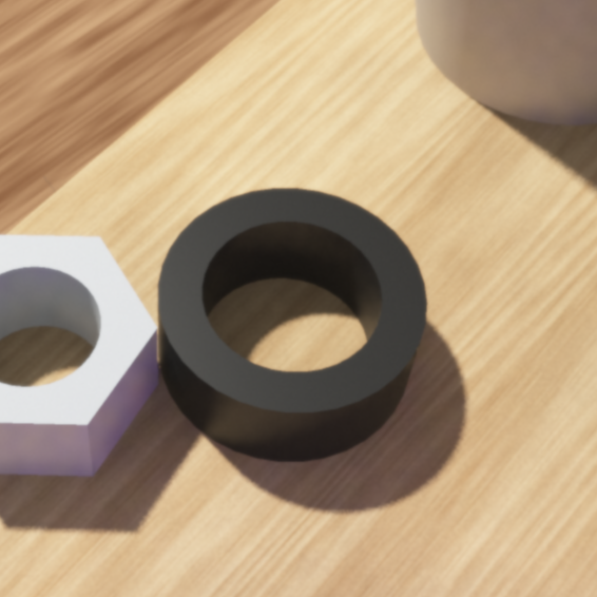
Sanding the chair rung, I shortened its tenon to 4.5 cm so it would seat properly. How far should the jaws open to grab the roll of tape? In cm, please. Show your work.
Depth: about 22.6 cm
Edges: (158, 324), (424, 324)
Size in the image = 424 - 158 = 266 px
Focal length: about 1290 px
Actual size = depth * size in the image / focal length = 22.6 * 266 / 1290 = 4.7 cm
